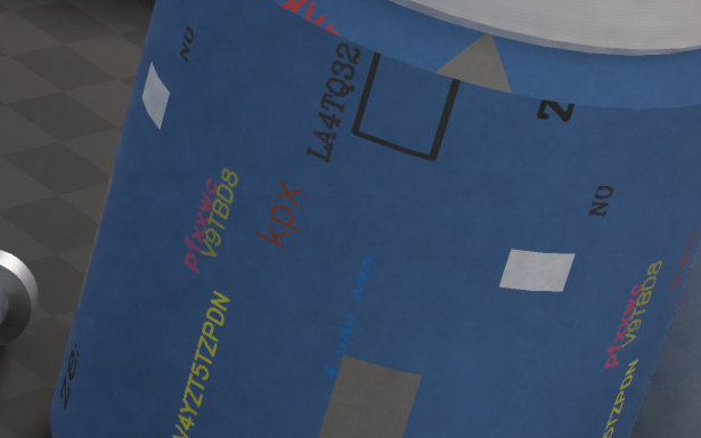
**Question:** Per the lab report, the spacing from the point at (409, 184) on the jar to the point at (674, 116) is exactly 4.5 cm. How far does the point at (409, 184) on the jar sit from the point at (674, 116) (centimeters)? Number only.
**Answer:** 4.5

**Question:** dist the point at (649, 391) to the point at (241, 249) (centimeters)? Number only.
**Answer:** 14

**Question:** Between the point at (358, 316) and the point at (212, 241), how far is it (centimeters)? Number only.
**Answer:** 2.8

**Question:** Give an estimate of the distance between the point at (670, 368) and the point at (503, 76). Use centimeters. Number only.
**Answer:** 14.4

